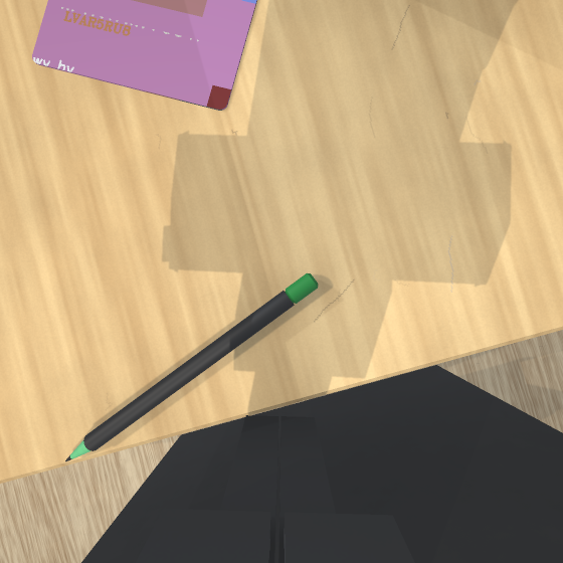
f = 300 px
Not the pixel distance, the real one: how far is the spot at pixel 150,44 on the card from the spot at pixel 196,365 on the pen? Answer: ~0.132 meters
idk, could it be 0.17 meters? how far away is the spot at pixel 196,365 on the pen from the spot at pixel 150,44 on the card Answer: ~0.132 meters
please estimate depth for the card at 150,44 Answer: ~0.123 meters
